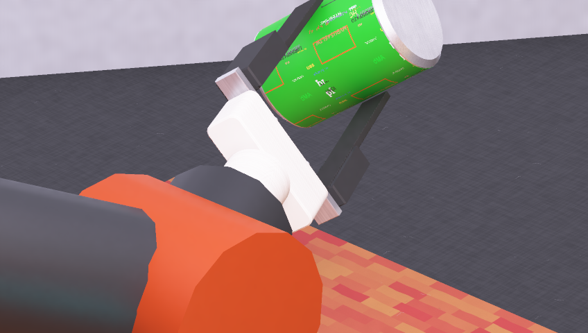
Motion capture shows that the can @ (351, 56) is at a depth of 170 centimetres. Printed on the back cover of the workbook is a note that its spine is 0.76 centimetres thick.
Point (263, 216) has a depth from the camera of 145.8 centimetres.
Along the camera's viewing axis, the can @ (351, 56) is 170 centimetres out.
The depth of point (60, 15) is 478 centimetres.
